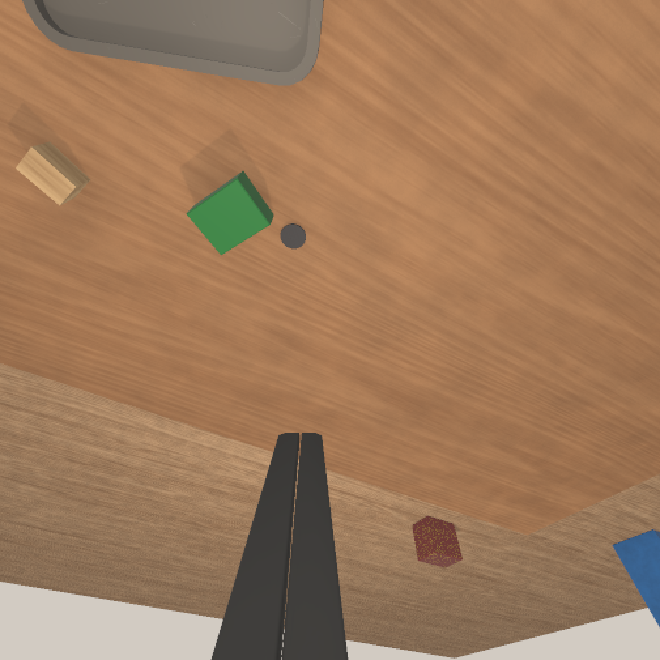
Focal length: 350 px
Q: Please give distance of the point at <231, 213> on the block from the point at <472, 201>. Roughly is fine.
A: I get 20 centimeters.
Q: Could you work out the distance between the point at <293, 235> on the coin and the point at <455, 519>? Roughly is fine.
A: Close to 238 centimeters.
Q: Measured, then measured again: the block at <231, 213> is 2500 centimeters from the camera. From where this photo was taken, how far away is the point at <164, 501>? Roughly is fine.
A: It's roughly 207 centimeters from the lens.
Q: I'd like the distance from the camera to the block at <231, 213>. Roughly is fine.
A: Roughly 28 centimeters. The 2500 centimeters figure must have the wrong number or unit.
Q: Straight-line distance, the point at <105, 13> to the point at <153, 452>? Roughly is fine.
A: My estimate is 191 centimeters.
